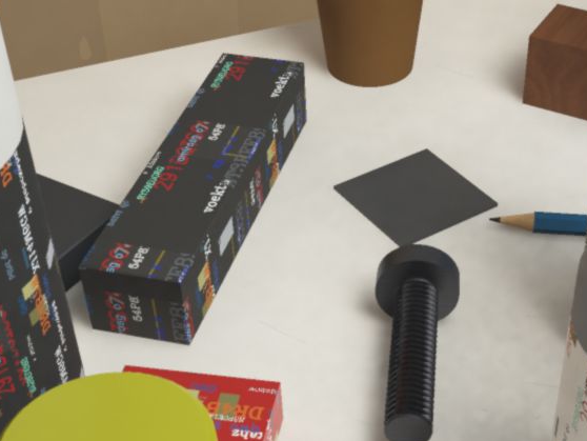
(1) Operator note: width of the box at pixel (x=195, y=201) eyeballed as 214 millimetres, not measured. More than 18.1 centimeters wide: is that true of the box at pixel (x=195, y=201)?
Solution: No
